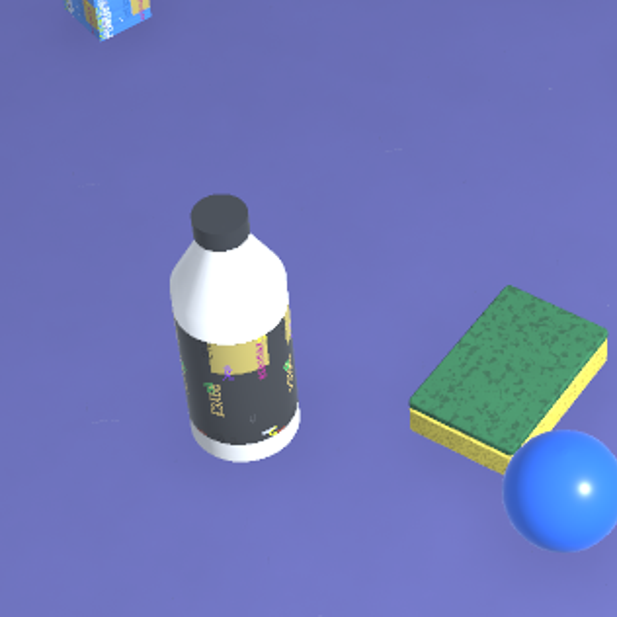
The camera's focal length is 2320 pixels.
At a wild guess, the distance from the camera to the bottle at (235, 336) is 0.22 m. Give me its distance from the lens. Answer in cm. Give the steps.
Physical size ≈ 6.1 cm
Opposite edges: (177, 333), (289, 321)
Apparent size = √((289 − 177)² + (333 − 321)²) = 113 px
Distance from the camera = focal length × physical size / apparent size = 2320 × 6.1 / 113 = 125.2 cm
